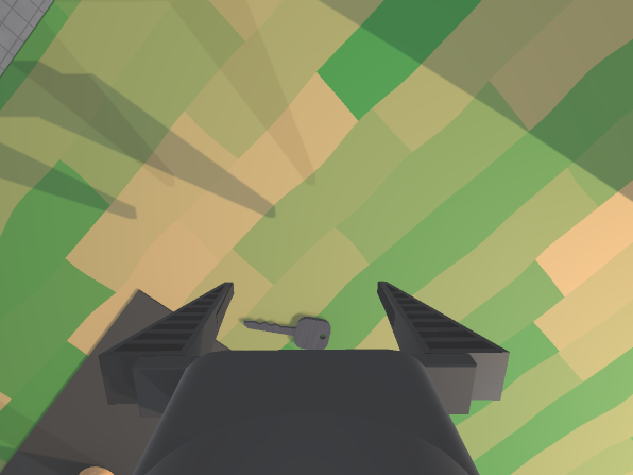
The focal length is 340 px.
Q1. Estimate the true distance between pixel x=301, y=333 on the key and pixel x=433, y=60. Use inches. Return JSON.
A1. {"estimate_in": 7}

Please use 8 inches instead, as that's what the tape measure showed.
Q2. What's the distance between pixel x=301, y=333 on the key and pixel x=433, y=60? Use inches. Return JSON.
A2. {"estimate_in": 8}

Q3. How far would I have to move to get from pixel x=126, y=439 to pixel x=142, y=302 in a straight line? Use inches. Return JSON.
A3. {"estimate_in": 5}

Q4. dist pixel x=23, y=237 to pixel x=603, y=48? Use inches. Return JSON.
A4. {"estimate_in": 15}

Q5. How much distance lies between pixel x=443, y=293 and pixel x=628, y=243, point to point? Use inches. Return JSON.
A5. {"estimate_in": 5}

